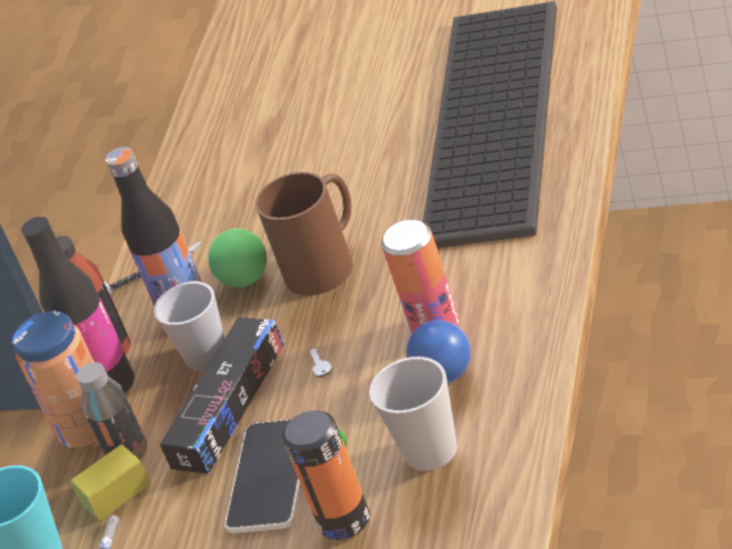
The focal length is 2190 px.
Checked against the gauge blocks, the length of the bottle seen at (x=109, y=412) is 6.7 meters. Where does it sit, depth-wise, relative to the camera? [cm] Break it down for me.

6.7 meters can't be right, so I'll go by the picture.
True size ≈ 10.1 cm
Edges: (86, 364), (125, 448)
Size in the image = √((125 - 86)² + (448 - 364)²) = 93 px
Depth = focal length × true size / size in the image = 2190 × 10.1 / 93 = 237.8 cm
